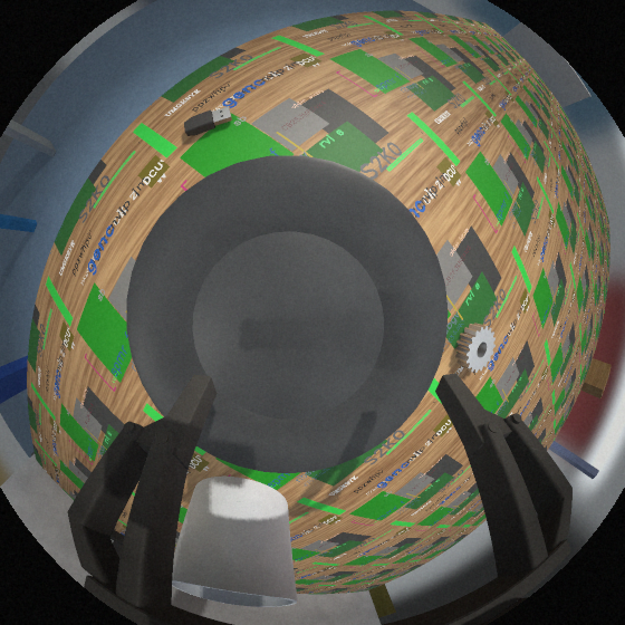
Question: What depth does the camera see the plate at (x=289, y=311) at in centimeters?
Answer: approximately 12.3 cm

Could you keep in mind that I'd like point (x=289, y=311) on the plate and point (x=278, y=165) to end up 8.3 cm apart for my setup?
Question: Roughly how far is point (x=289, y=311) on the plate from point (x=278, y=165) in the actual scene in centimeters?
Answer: approximately 8.2 cm

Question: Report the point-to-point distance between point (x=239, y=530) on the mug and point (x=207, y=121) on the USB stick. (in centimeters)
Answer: approximately 26.6 cm

